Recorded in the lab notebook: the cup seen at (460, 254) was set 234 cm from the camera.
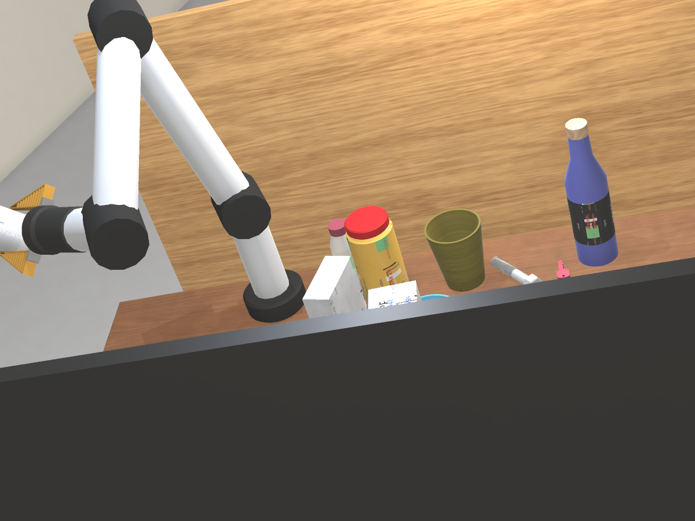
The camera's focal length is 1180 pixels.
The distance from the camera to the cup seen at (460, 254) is 234 cm.
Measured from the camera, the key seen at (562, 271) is 238 cm away.
